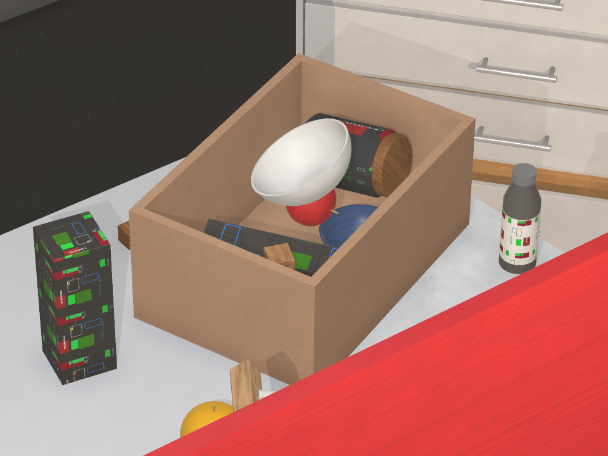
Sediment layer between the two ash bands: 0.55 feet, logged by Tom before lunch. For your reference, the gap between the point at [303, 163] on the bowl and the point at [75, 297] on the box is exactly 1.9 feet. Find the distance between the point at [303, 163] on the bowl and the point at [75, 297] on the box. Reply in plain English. The Euclidean distance from the point at [303, 163] on the bowl to the point at [75, 297] on the box measures 1.9 feet.
